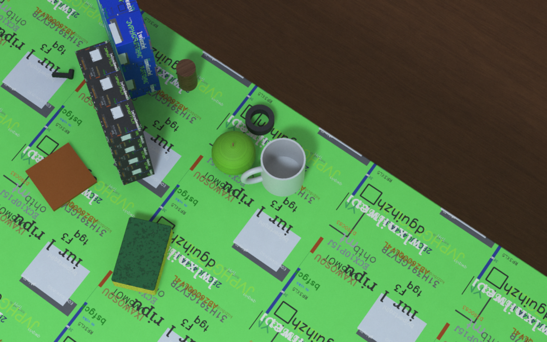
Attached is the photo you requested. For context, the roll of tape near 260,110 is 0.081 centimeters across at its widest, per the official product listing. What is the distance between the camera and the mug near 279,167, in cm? That's 199 centimeters.
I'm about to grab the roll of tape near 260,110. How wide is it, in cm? That 0.081 centimeters doesn't fit this picture. I'd estimate 5 centimeters.
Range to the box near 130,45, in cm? Estimated at 185 centimeters.
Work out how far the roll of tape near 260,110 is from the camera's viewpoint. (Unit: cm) Its depth is about 202 centimeters.
